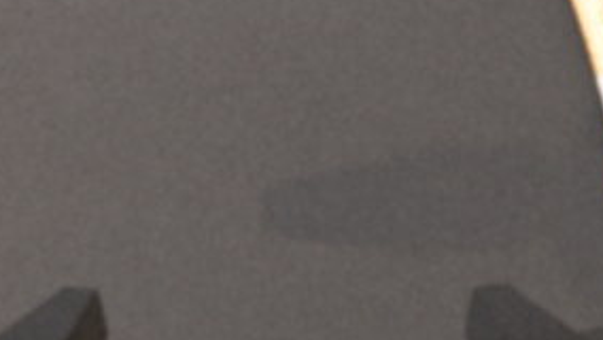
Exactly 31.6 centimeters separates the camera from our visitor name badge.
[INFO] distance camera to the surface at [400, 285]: 14.8 centimeters
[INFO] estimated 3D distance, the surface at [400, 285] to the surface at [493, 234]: 2.9 centimeters
